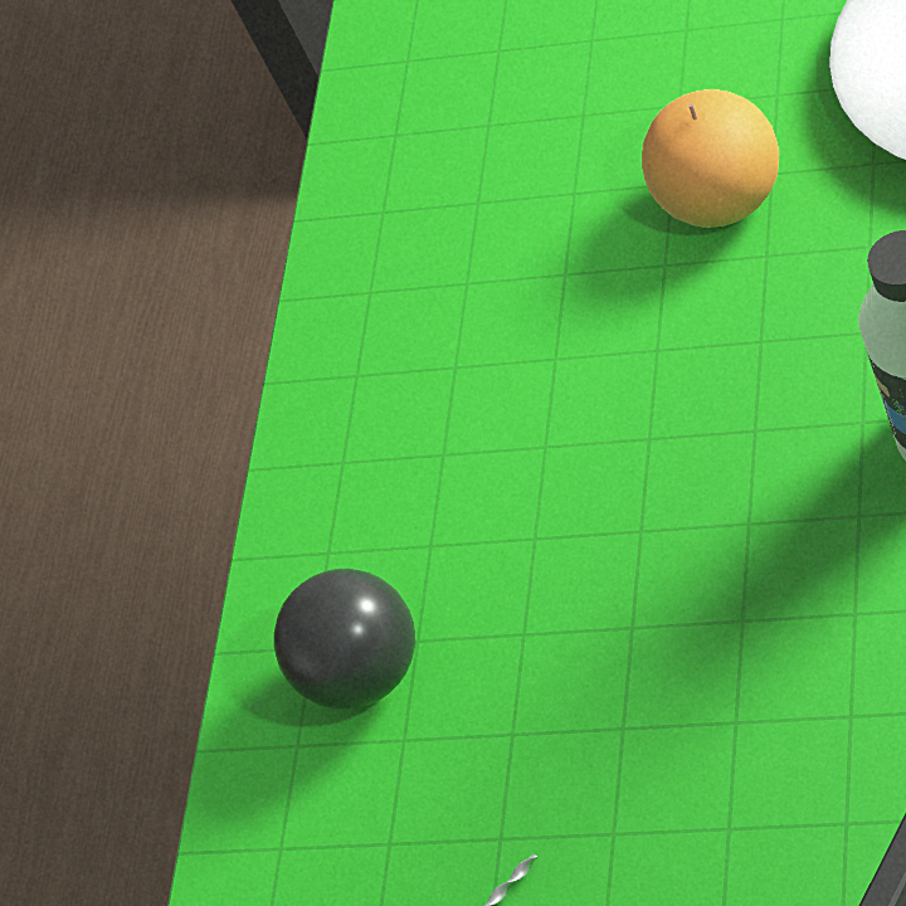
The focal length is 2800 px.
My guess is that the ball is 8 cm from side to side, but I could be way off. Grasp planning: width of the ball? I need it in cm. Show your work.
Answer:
Depth ≈ 130.8 cm
Opposite edges: (273, 639), (414, 639)
Apparent size = 414 − 273 = 141 px
Real size = depth × apparent size ÷ focal length = 130.8 × 141 ÷ 2800 = 6.6 cm
